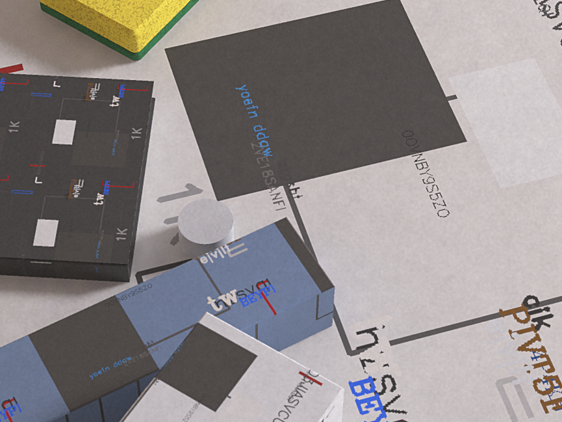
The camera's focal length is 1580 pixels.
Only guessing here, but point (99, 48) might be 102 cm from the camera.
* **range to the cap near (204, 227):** 80 cm
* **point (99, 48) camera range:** 89 cm
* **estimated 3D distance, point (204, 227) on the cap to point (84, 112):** 10 cm
